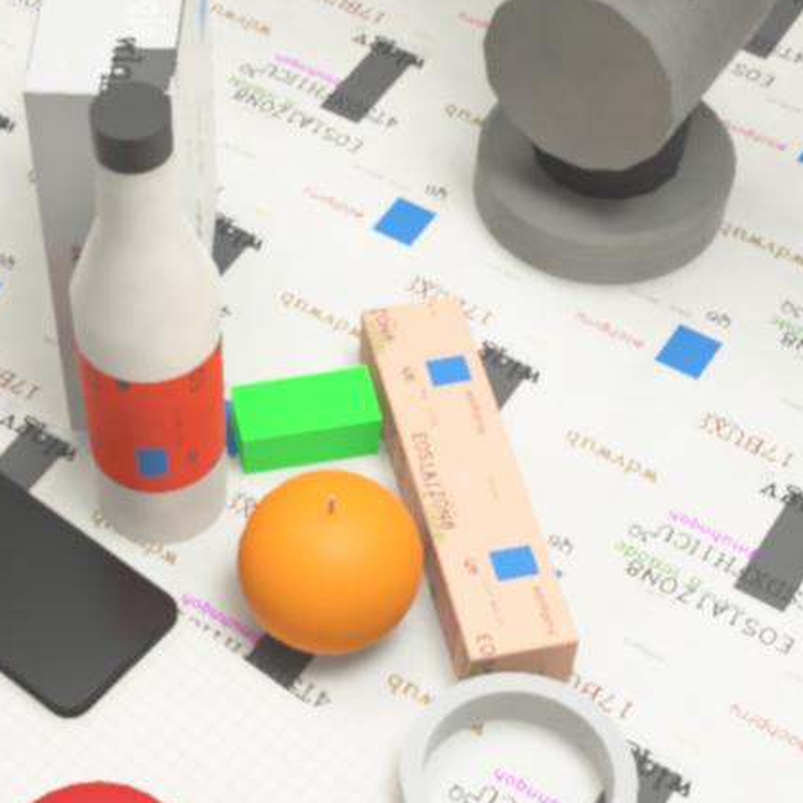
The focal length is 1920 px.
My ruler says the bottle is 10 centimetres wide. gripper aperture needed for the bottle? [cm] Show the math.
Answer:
Actual size ≈ 10.0 cm (from the question)
So the width is 10.0 cm.
